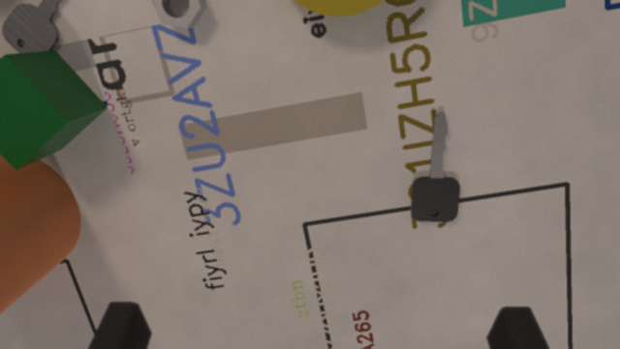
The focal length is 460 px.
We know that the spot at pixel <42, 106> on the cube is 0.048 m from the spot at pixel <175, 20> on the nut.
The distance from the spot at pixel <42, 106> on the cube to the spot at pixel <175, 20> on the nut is 0.048 m.
